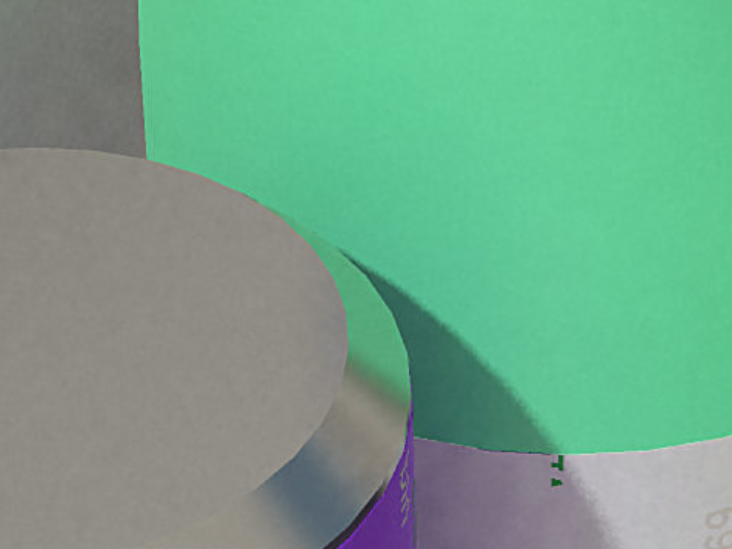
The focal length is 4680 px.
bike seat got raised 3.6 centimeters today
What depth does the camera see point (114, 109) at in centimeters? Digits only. 40.1
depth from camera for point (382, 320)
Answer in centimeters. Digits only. 31.3
